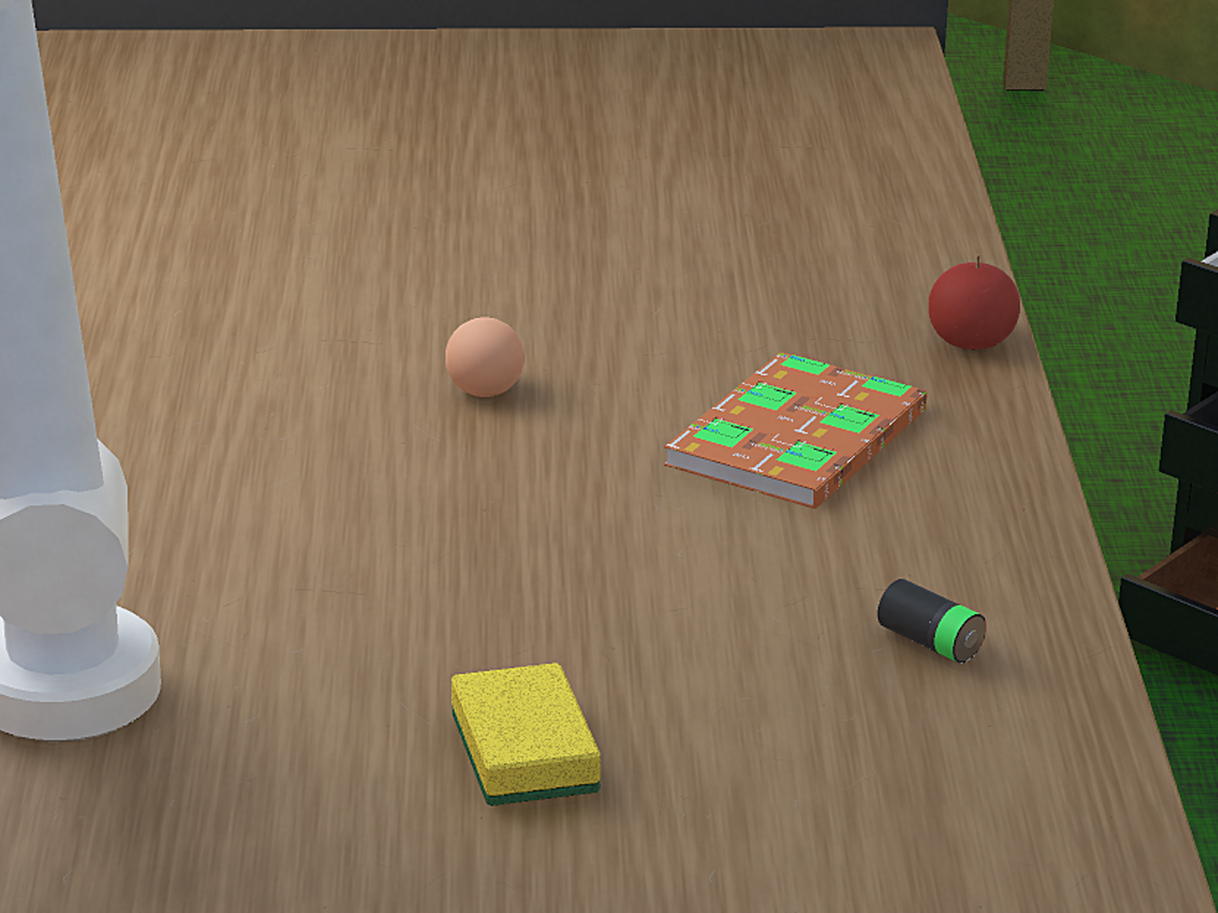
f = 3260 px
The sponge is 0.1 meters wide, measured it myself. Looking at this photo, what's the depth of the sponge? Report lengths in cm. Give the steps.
Real size = 10.0 cm (given)
Opposite edges: (464, 741), (586, 726)
Size in pixels = √((586 − 464)² + (741 − 726)²) = 123 px
Depth = focal length × real size ÷ size in pixels = 3260 × 10.0 ÷ 123 = 265.0 cm
